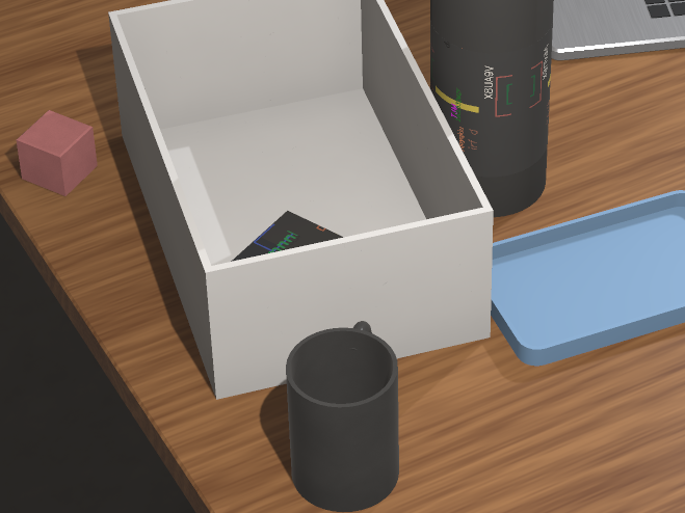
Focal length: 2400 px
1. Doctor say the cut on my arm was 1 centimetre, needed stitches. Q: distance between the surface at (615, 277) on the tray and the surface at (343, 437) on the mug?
30 centimetres
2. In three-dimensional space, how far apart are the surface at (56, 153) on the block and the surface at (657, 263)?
45 centimetres
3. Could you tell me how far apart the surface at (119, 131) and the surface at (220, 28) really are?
12 centimetres
